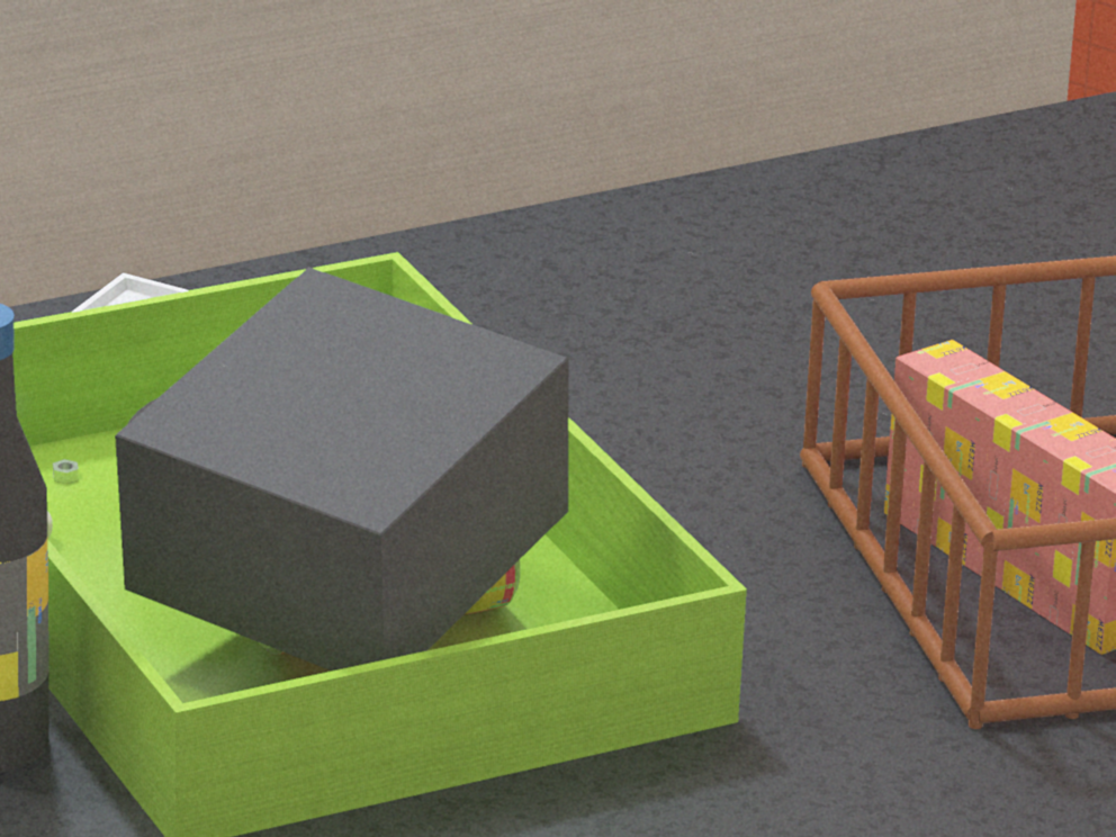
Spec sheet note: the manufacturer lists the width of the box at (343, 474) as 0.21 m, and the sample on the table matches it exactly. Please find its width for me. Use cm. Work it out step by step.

True size = 21.0 cm (from the question)
No estimate is needed, so the answer is 21.0 cm.
